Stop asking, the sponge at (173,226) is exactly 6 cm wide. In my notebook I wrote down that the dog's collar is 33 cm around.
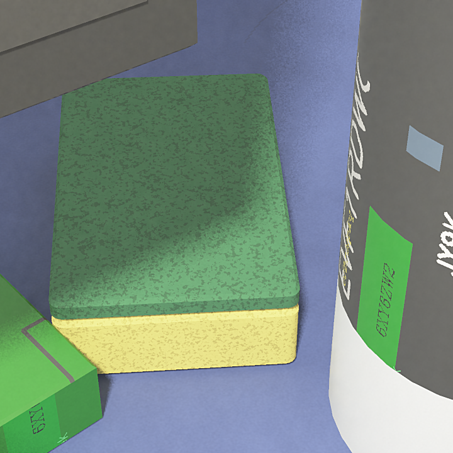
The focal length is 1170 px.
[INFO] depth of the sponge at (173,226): 30 cm
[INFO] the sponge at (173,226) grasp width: 6 cm
